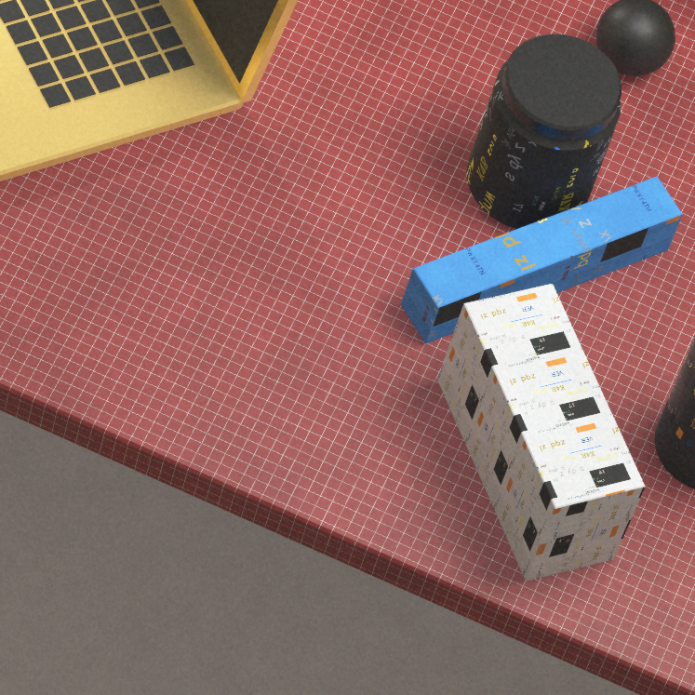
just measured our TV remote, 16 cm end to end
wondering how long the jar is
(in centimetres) 14 cm
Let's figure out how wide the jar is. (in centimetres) 9 cm
